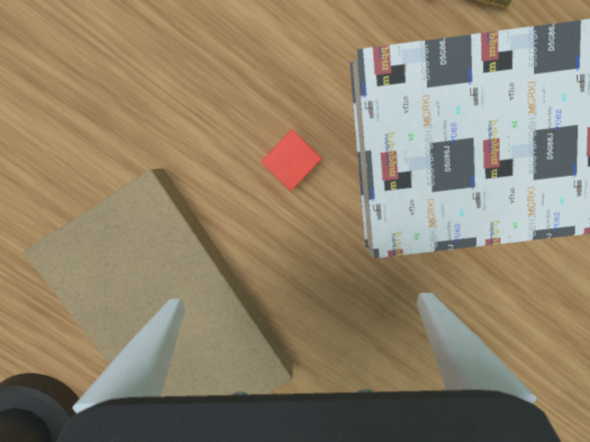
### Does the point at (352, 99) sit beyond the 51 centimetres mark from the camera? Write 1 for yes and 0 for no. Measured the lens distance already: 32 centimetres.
0

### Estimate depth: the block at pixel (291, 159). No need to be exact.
Roughly 31 centimetres.

